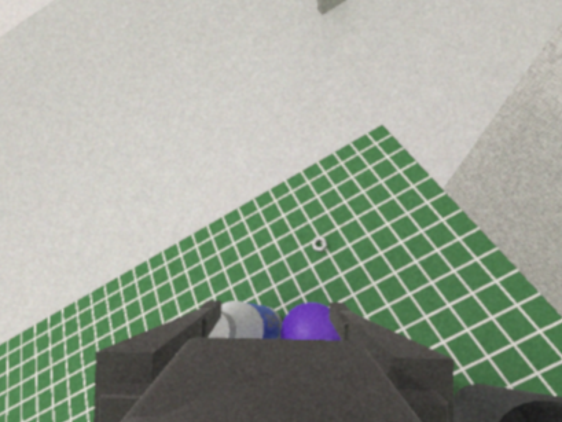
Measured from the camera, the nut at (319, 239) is 32 cm away.
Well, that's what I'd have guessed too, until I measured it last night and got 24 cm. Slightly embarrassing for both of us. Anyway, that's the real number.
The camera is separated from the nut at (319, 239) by 24 cm.
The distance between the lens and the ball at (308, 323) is 17 cm.
